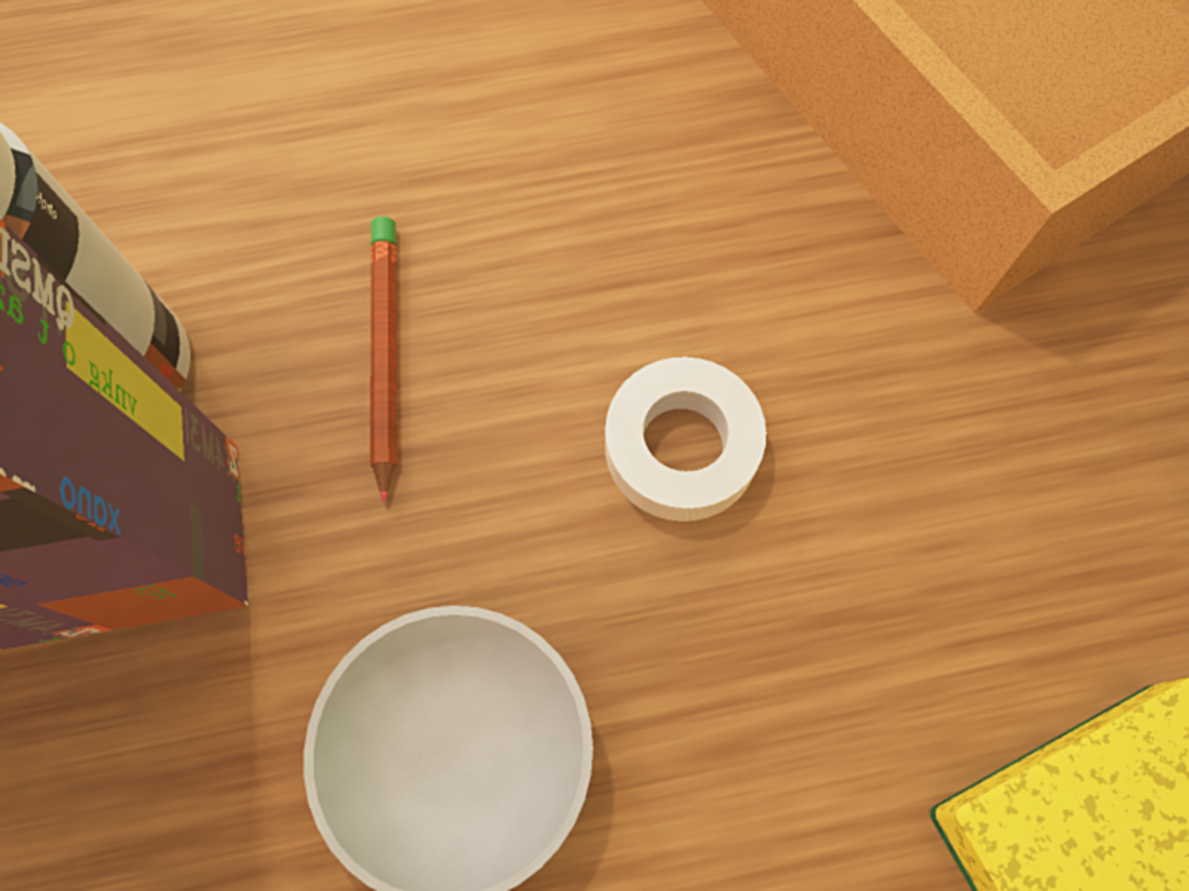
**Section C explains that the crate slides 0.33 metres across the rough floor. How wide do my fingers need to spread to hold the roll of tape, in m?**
0.059 m

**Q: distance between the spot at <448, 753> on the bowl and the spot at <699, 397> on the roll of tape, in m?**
0.158 m

